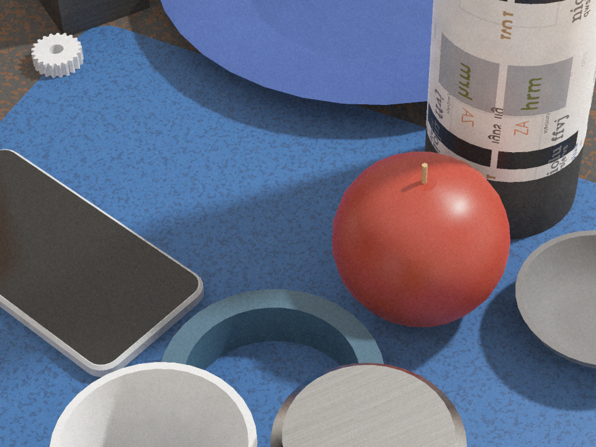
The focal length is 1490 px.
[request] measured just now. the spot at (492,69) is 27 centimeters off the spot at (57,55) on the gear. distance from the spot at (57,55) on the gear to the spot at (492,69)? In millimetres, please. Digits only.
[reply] 270
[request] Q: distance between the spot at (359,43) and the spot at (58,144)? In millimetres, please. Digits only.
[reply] 174
